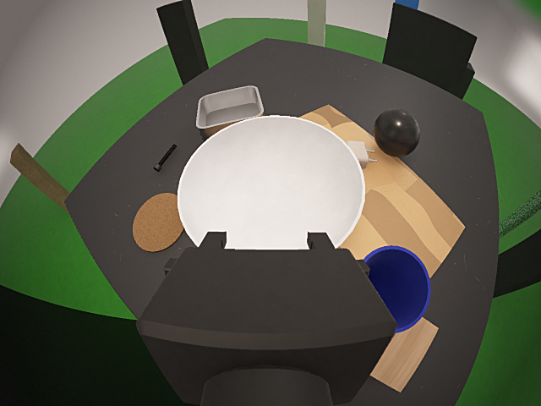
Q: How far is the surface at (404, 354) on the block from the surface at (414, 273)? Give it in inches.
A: 3 in
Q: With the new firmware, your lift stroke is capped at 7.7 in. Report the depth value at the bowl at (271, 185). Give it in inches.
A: 11.4 in
